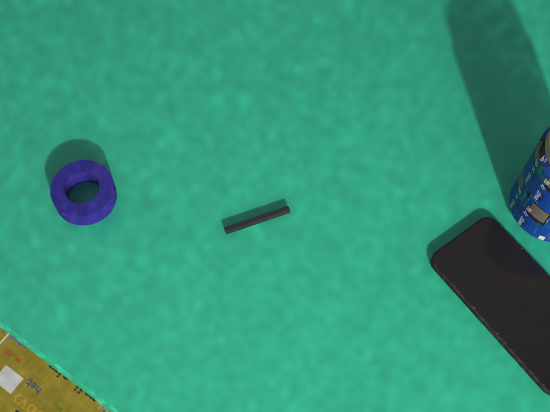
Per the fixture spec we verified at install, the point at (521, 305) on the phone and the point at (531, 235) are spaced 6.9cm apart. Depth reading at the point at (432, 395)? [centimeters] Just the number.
69.6
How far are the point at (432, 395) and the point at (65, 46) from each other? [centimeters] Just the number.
49.2
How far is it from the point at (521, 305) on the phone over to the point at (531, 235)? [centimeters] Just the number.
6.9
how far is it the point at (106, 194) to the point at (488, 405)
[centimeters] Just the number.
37.4
